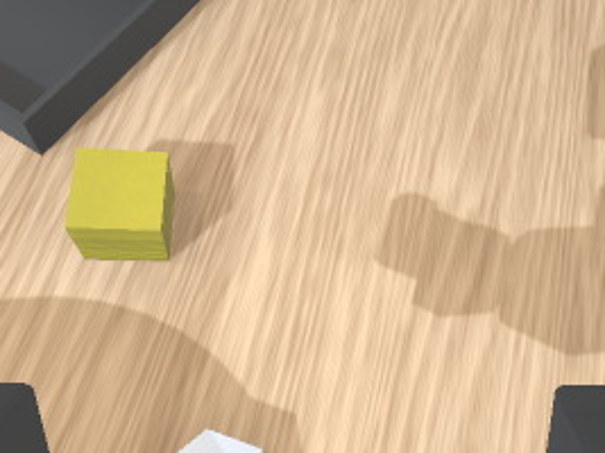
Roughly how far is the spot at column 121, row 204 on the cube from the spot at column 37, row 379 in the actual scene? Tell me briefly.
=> Roughly 6.6 centimeters.
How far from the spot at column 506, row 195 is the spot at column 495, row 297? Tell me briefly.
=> About 5 centimeters.
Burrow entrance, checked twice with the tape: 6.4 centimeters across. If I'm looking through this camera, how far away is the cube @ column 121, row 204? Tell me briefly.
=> Depth: 20.3 centimeters.
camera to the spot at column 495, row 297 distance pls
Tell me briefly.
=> 23.7 centimeters or so.
